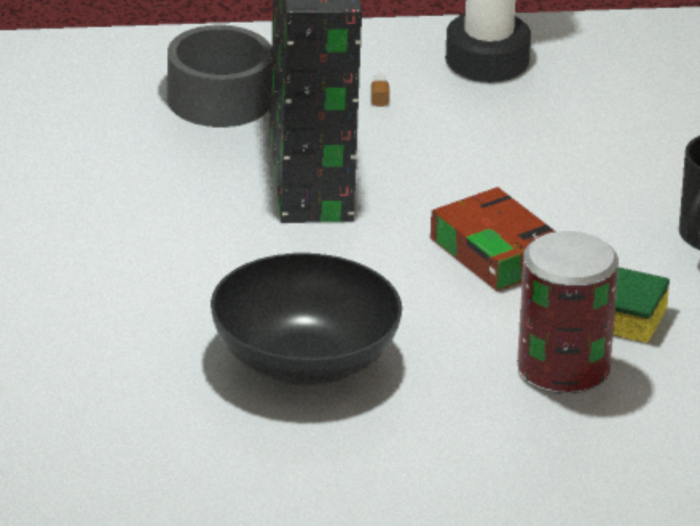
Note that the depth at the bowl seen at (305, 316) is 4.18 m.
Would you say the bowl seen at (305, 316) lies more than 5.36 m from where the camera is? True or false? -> False.
